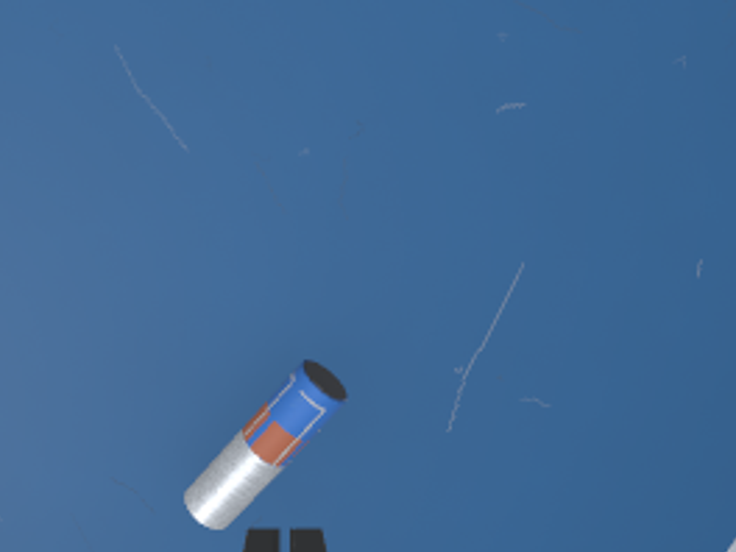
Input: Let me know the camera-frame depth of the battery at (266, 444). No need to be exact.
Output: 18 centimeters
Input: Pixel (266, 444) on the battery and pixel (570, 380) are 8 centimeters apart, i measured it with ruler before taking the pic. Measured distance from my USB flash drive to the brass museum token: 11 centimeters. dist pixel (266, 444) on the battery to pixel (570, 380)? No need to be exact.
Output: 8 centimeters
